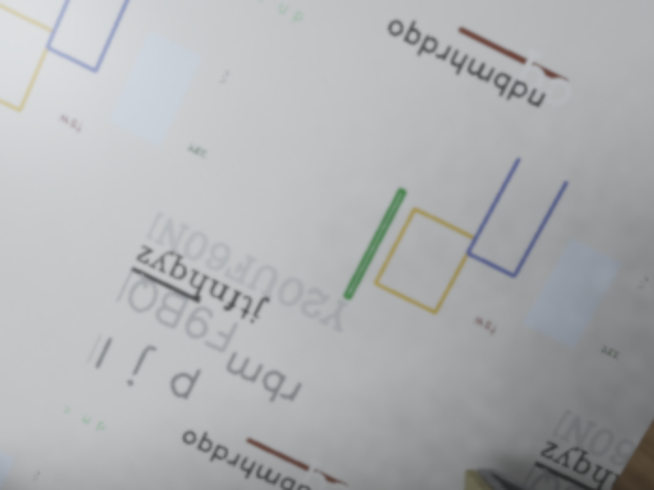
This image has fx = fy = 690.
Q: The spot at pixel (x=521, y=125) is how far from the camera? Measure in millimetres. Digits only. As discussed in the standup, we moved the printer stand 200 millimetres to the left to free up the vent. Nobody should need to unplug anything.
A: 138
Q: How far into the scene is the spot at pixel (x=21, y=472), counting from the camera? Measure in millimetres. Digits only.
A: 138
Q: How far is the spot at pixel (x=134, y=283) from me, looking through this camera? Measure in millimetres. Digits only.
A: 135
